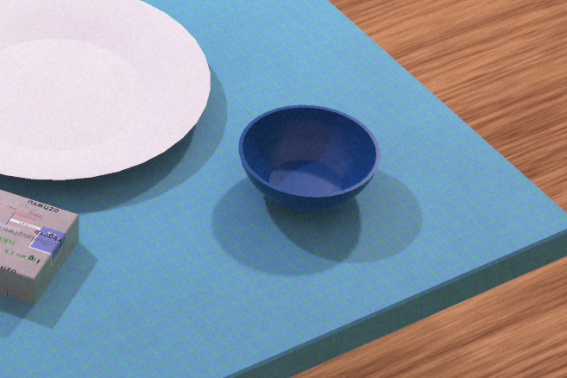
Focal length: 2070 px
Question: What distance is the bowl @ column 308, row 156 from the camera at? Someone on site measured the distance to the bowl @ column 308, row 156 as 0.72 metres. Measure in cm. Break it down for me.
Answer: Distance ≈ 72.0 cm, as given
No estimate is needed, so the answer is 72.0 cm.
